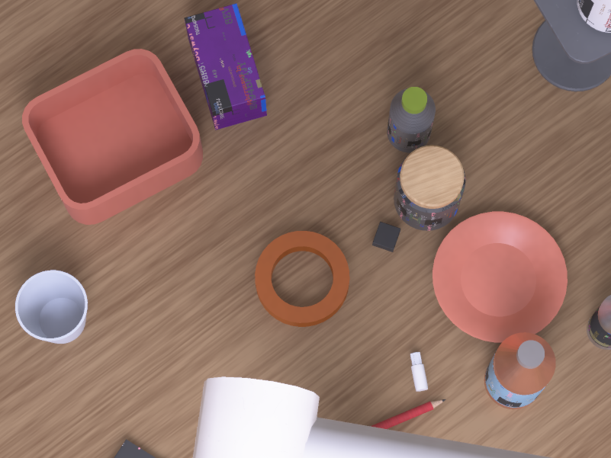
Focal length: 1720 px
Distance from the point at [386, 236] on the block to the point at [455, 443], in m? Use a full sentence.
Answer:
The distance from the point at [386, 236] on the block to the point at [455, 443] is 0.69 m.
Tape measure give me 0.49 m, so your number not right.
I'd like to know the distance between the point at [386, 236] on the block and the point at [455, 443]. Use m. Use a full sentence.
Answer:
The 3D distance between the point at [386, 236] on the block and the point at [455, 443] comes to 0.49 m.
